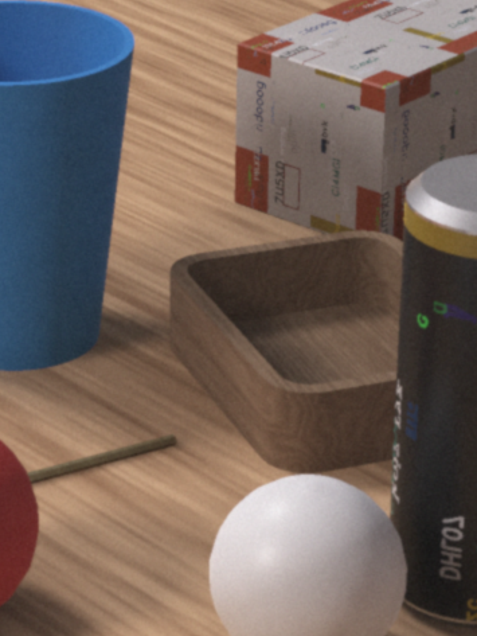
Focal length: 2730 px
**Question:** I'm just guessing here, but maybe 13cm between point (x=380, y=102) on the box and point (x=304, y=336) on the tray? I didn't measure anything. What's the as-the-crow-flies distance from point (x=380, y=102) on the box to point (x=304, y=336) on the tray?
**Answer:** 10.5cm.

